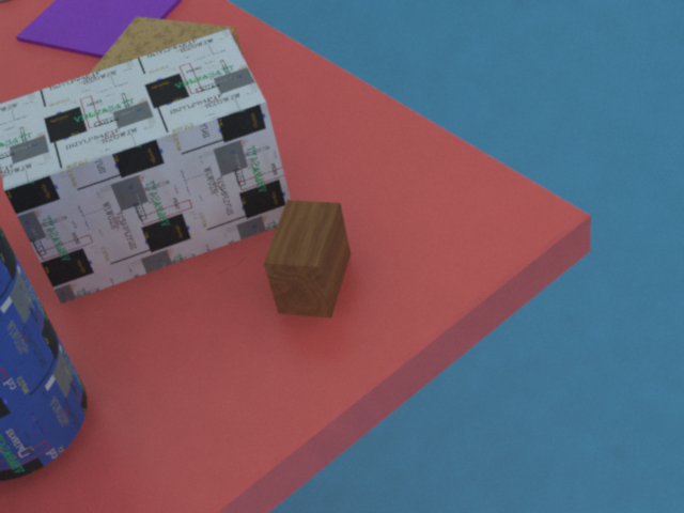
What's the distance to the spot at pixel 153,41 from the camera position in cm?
67.3
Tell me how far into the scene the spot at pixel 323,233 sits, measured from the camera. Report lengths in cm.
51.5
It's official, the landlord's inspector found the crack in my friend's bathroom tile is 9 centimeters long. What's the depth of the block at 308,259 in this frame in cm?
50.5
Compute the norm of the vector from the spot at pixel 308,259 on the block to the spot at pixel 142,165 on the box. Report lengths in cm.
9.1
